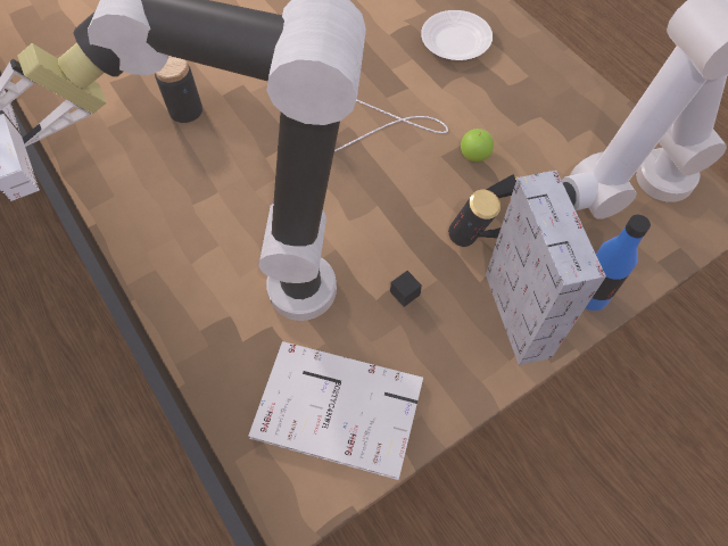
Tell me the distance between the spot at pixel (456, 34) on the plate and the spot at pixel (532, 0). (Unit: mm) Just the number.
1520
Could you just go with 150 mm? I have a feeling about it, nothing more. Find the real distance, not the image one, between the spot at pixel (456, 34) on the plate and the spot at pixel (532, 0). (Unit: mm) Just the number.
1520
